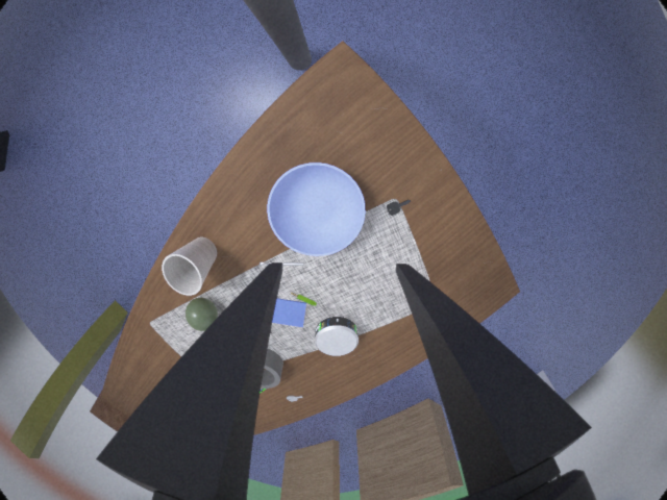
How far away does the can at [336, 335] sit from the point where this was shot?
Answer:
45.7 centimetres.
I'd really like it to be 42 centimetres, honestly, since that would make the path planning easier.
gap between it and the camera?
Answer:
45.7 centimetres.
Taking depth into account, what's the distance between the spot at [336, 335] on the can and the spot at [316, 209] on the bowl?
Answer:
23.5 centimetres.
